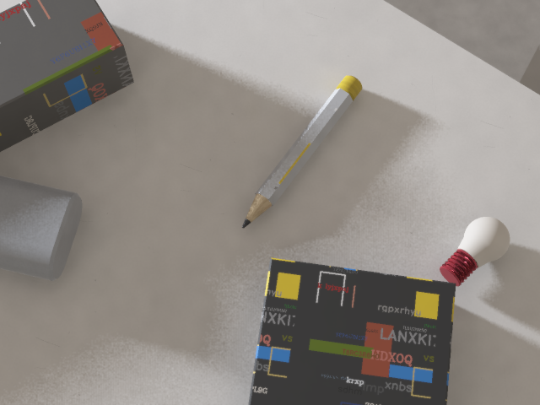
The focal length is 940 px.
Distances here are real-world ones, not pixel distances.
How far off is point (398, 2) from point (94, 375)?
29.5 in.
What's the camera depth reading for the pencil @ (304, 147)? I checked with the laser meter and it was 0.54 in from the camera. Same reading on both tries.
It looks closer to 17 in, so I'd double-check that 0.54 in.
